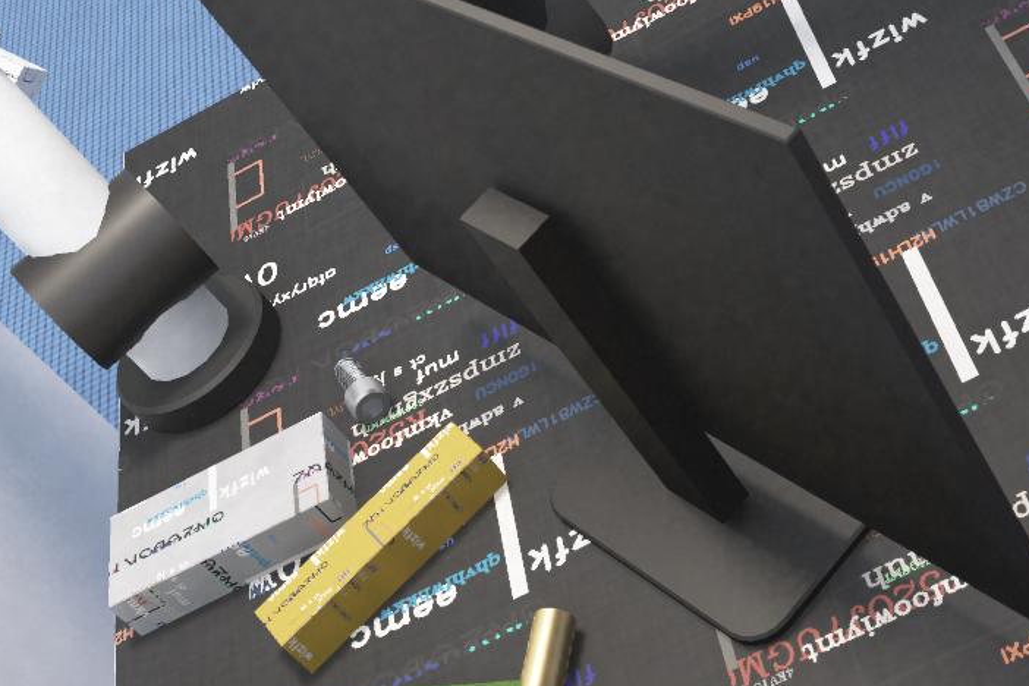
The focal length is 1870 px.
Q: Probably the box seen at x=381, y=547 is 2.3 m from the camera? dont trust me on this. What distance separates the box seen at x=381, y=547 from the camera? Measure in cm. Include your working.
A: Real span ≈ 17.9 cm
Endpoints: (282, 643), (479, 449)
Span in pixels = √((479 - 282)² + (643 - 449)²) = 276 px
Depth = focal length · real span / span in pixels = 1870 · 17.9 / 276 = 121.3 cm
